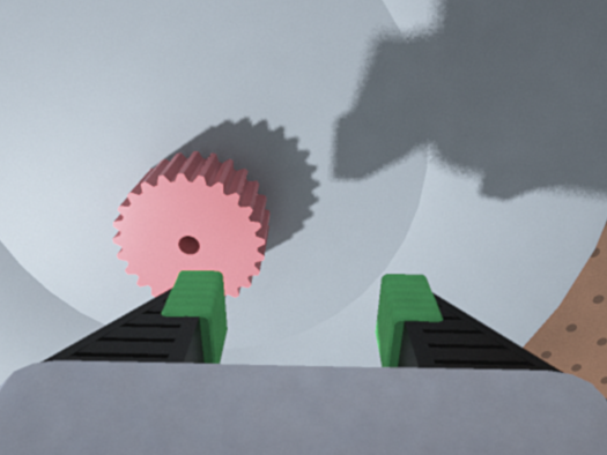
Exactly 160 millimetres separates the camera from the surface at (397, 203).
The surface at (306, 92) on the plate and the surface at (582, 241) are 99 millimetres apart.
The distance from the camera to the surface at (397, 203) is 160 millimetres.
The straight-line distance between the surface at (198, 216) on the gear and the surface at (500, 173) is 93 millimetres.
